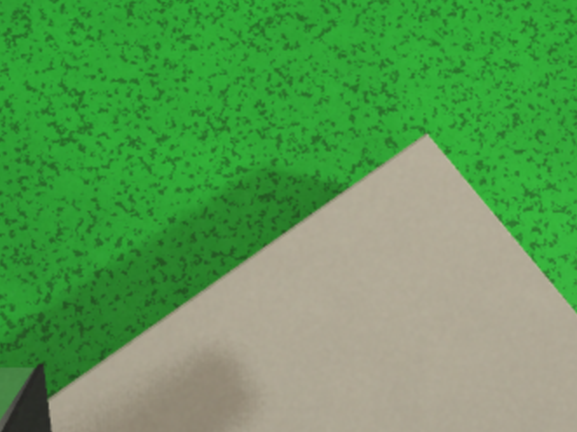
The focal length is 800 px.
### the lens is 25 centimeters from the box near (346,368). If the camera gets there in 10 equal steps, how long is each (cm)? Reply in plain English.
That would be 2.5 centimeters.

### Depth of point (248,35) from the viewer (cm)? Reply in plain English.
36.4 centimeters from the camera.

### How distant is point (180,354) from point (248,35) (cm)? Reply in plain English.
Straight line: 17.2 centimeters.

